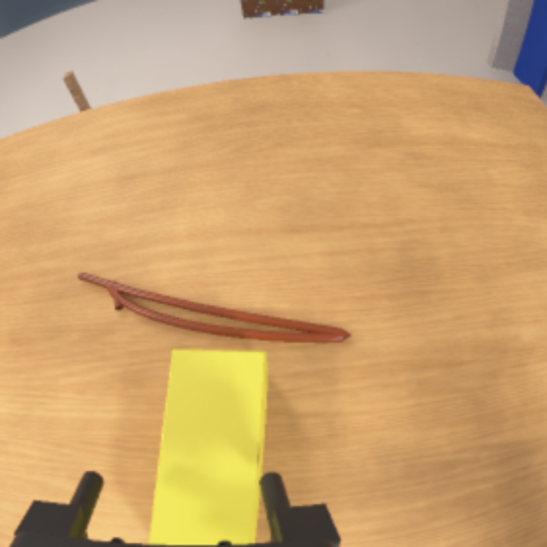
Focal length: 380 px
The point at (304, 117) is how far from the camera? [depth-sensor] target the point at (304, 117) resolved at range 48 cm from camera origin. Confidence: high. 48 cm.
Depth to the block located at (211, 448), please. Roughly 23 cm.
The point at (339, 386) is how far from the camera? Roughly 31 cm.
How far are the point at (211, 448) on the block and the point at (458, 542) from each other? Roughly 23 cm.
